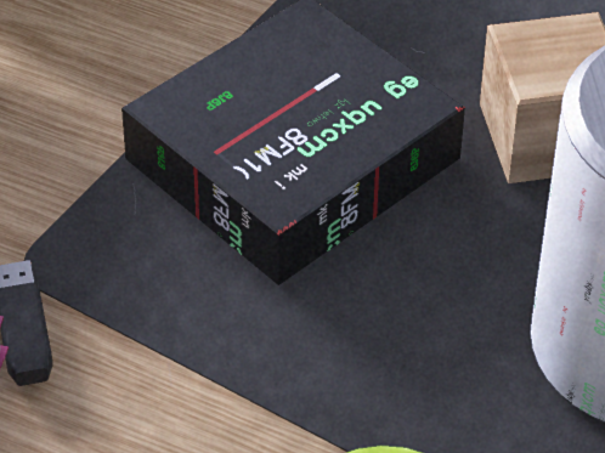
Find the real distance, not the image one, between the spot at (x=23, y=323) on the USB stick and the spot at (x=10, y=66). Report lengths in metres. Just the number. 0.133
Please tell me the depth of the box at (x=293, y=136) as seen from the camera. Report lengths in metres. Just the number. 0.669
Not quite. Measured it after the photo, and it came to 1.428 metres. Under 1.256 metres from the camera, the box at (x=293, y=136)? no
